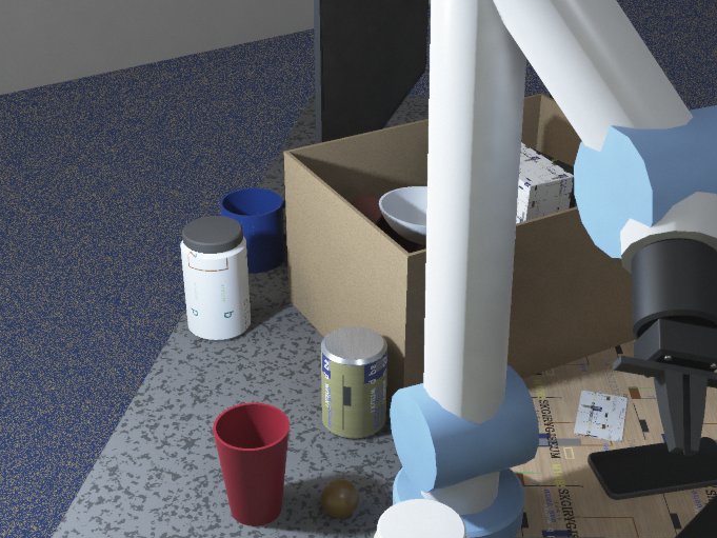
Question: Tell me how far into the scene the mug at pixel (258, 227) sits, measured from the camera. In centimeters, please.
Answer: around 155.2 cm

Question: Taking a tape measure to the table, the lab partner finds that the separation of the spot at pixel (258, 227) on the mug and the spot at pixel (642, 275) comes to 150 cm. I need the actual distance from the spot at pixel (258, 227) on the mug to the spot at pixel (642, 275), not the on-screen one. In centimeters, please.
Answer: 150 cm

